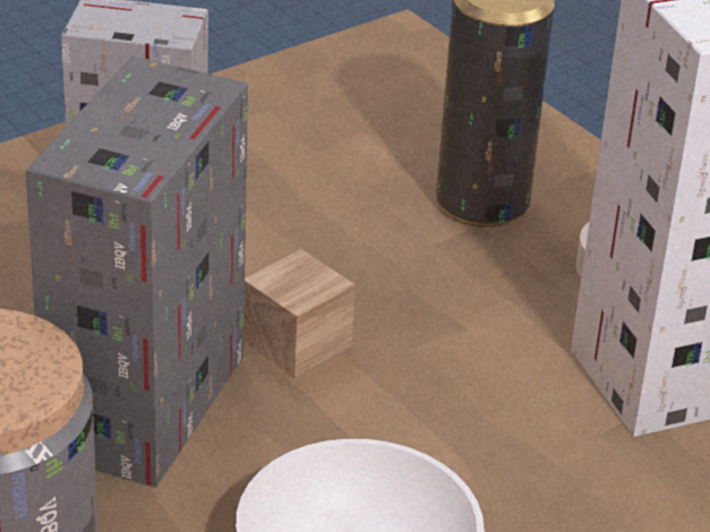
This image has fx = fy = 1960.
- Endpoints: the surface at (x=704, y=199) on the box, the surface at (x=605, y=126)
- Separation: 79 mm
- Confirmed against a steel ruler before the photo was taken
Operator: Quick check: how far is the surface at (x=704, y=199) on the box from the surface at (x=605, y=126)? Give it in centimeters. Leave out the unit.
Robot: 7.9
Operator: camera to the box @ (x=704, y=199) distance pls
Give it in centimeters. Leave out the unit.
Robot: 98.2
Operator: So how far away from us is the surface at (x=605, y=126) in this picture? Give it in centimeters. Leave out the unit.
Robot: 103.4
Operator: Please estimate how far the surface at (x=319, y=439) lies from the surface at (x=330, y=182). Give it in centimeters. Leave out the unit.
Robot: 24.8
